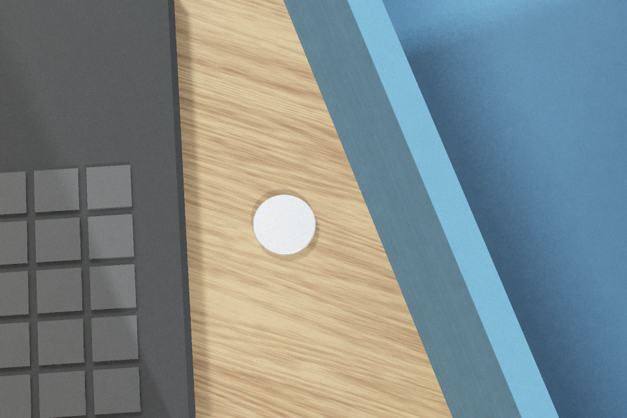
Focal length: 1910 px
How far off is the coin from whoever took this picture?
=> 701 millimetres
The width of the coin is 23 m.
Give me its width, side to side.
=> It looks closer to 23 millimetres, so I'd double-check that 23 m.
